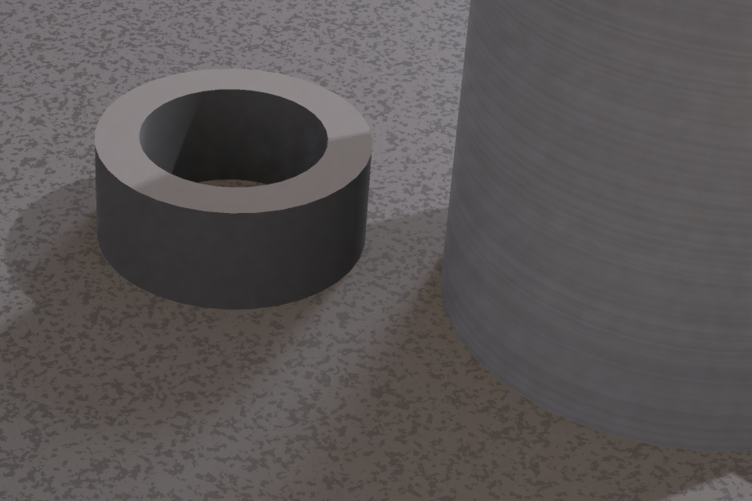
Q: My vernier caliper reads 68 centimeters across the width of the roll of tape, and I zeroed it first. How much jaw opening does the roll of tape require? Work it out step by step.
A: 68 centimeters can't be right, so I'll go by the picture.
Depth ≈ 28.9 cm
Edge pixels: (95, 189), (368, 189)
Size in the image = 368 - 95 = 273 px
Focal length ≈ 1740 px
Real size = depth × size in the image / focal length = 28.9 × 273 / 1740 = 4.5 cm
